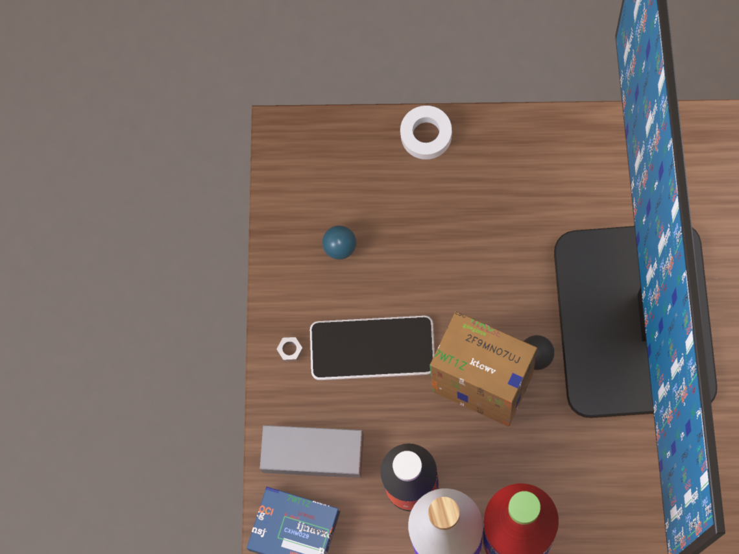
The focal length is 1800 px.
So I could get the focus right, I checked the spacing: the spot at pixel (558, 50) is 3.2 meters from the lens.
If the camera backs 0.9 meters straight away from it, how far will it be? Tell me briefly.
That would be 4.1 meters.
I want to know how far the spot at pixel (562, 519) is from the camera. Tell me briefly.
2.12 meters from the camera.
